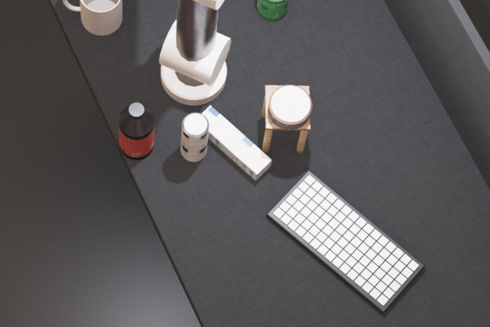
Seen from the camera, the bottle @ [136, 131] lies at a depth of 3.11 meters.
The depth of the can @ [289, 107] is 3.1 meters.
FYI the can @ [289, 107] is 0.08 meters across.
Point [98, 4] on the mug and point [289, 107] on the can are 0.49 meters apart.
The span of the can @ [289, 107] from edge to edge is 0.08 meters.
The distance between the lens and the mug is 3.2 meters.
